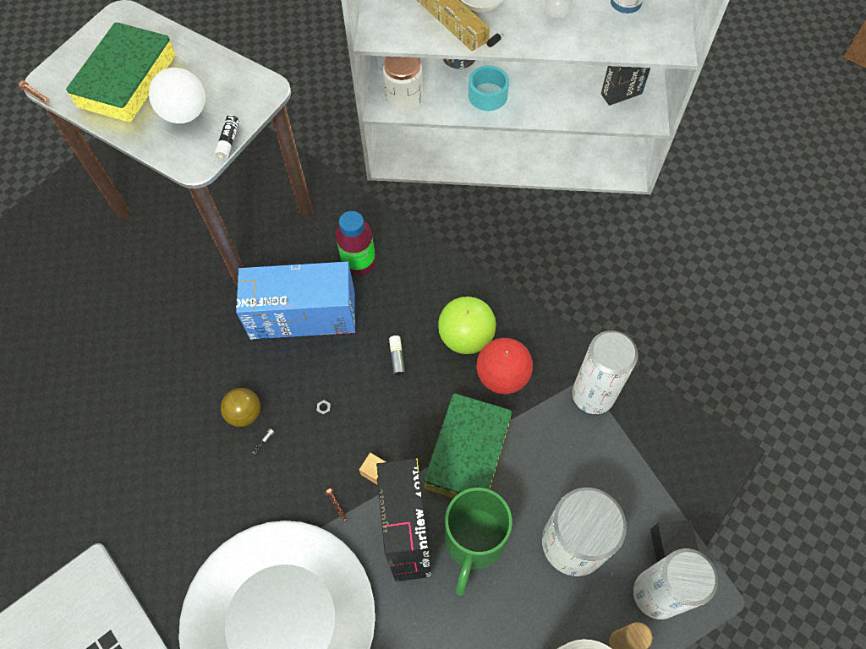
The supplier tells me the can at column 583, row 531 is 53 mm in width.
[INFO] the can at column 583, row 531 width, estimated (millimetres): 53
